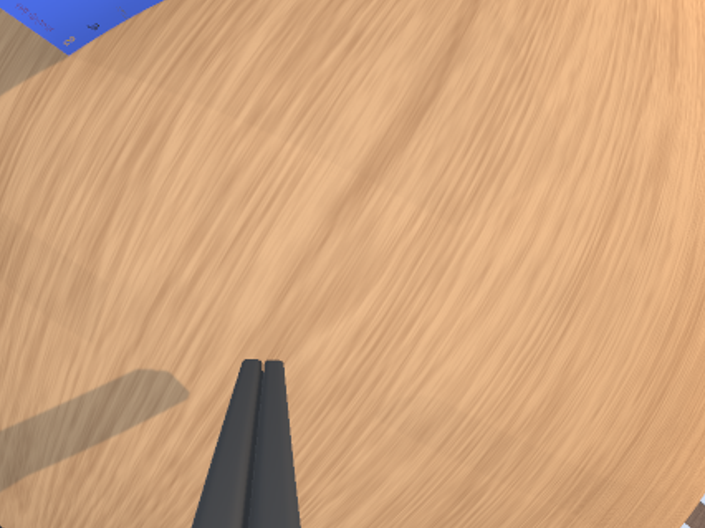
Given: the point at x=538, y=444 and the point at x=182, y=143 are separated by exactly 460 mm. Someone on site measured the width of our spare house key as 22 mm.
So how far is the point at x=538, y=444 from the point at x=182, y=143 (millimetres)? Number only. 460
